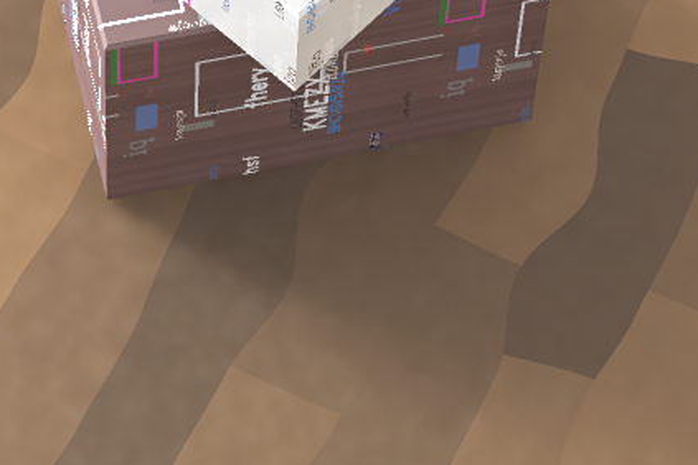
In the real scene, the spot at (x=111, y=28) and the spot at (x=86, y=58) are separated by 3.6 centimeters, point to point.
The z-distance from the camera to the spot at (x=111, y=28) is 83 centimeters.
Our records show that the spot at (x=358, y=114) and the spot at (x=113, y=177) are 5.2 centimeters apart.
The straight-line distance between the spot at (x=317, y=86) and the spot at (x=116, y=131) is 4.2 centimeters.
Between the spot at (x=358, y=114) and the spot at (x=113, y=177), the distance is 5.2 centimeters.
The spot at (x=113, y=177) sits 91.1 centimeters from the camera.
